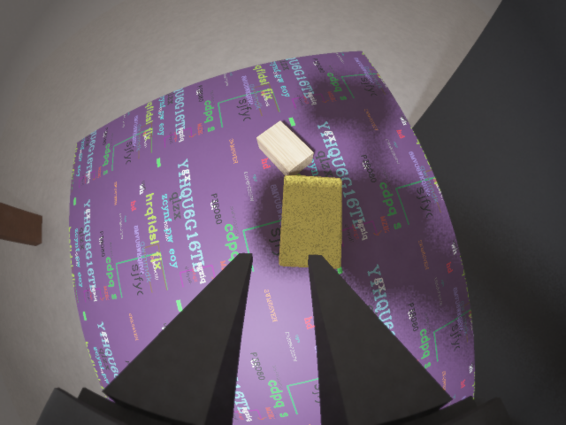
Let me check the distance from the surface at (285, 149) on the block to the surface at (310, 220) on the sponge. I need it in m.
That's roughly 0.089 meters.
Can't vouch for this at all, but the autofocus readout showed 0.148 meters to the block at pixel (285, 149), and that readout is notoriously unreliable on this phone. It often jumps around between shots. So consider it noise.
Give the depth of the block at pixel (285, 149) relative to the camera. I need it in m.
Around 0.247 meters.
